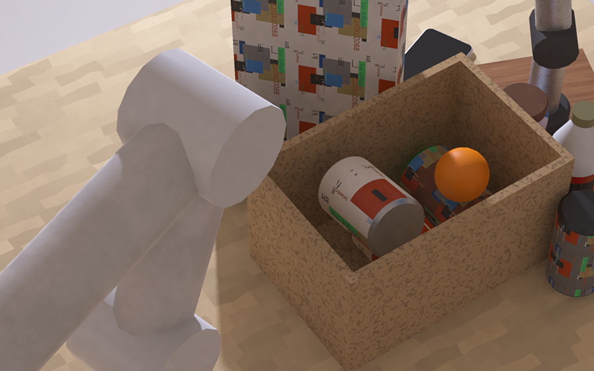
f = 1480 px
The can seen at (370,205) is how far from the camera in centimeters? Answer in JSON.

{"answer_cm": 158}

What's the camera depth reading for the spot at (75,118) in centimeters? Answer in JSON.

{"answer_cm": 189}

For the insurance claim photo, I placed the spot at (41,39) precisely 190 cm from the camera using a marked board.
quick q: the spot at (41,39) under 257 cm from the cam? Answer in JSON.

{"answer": true}

